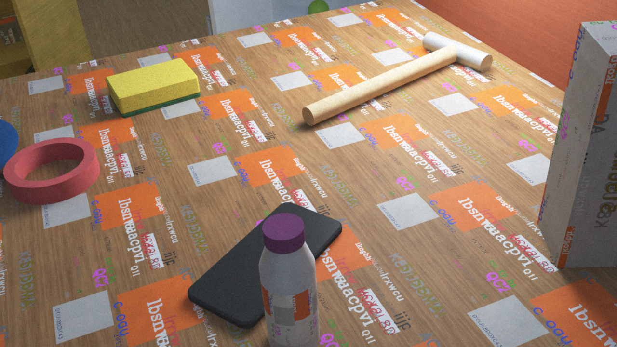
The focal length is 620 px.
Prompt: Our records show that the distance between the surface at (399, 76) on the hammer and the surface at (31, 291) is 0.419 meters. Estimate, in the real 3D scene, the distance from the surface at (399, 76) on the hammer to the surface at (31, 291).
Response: 0.419 meters

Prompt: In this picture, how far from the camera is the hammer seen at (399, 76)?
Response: approx. 0.674 meters

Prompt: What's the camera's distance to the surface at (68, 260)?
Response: approx. 0.487 meters

